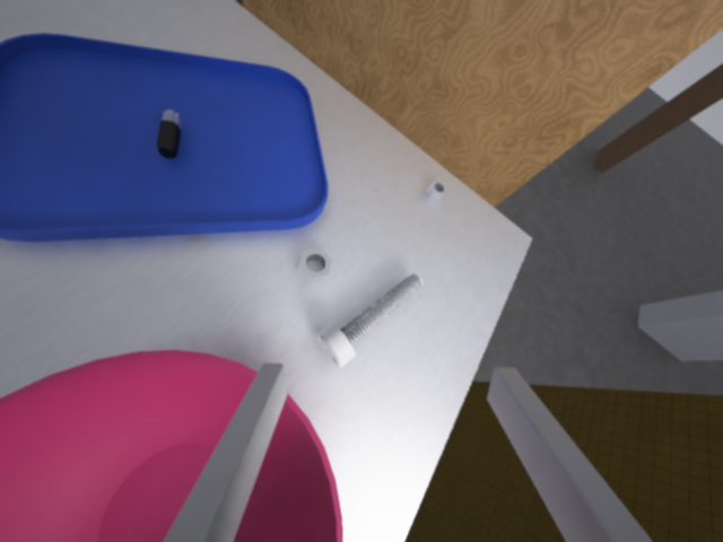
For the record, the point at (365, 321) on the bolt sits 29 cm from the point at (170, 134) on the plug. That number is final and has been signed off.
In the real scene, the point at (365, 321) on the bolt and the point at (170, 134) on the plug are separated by 29 cm, point to point.
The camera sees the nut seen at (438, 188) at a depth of 38 cm.
